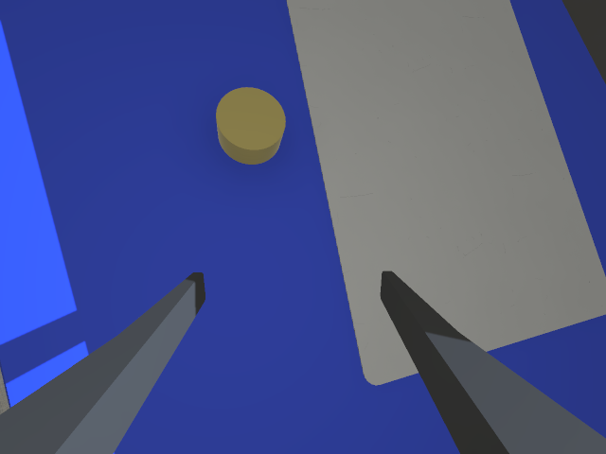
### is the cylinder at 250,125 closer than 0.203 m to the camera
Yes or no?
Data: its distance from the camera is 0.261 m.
no

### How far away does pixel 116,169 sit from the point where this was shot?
0.26 m

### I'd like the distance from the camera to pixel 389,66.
0.351 m

